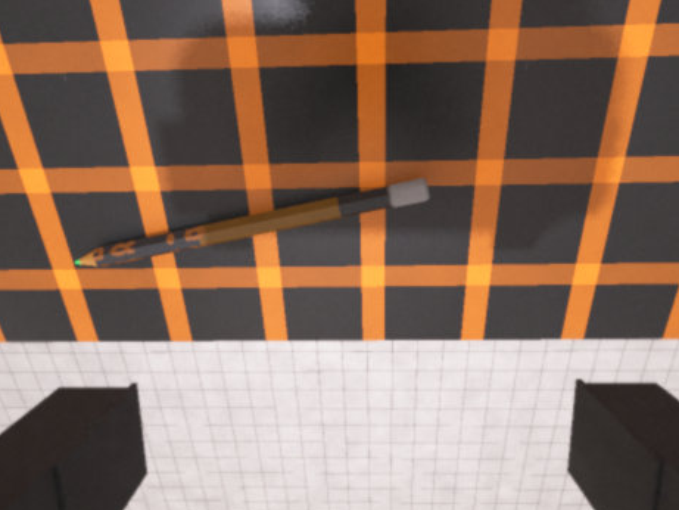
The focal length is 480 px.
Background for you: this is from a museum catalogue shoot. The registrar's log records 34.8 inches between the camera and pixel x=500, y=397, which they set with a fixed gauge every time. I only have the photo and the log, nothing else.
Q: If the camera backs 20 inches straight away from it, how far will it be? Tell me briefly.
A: Going by the figure you gave, it's 54.8 inches.
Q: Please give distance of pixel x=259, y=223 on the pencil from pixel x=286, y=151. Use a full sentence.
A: Measured point to point, pixel x=259, y=223 on the pencil and pixel x=286, y=151 are 0.9 inches apart.
